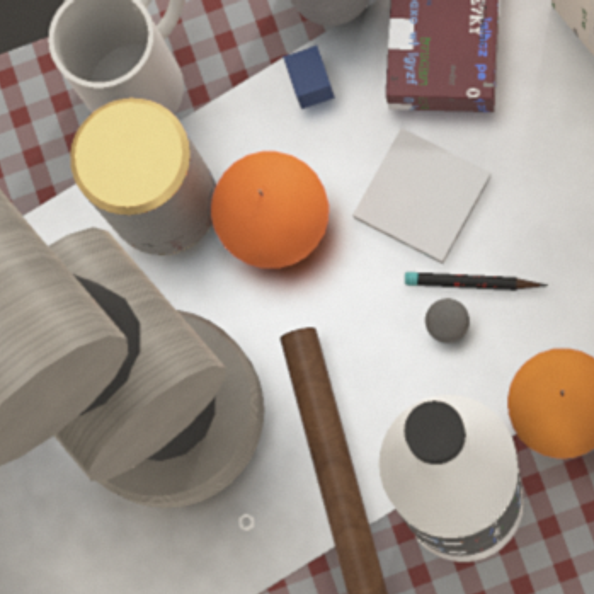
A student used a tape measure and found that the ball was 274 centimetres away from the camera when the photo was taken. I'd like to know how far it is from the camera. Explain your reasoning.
Distance from the camera ≈ 274.0 cm (given)
Answer: 274.0 cm
